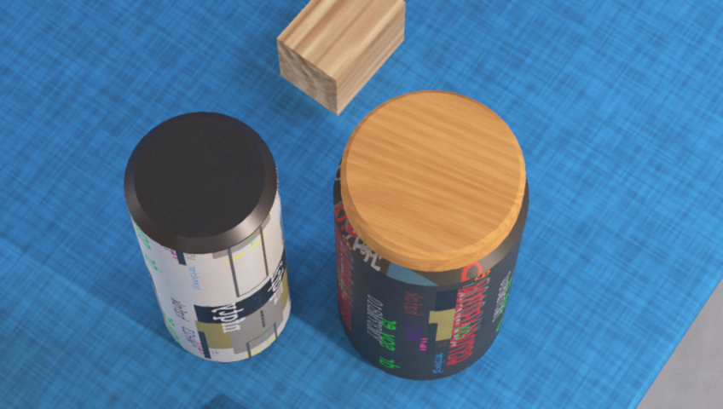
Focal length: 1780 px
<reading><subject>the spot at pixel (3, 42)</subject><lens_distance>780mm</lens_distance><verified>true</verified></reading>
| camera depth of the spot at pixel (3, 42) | 780mm |
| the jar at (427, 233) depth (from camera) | 596mm |
